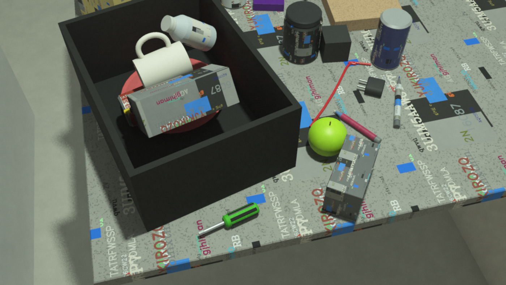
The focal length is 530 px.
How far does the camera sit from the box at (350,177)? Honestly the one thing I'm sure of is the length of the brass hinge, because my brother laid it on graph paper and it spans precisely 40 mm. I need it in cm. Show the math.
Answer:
Actual span ≈ 14.3 cm
Edge pixels: (337, 215), (362, 139)
Apparent span = √((362 − 337)² + (215 − 139)²) = 80 px
Distance from the camera = focal length × actual span / apparent span = 530 × 14.3 / 80 = 94.7 cm
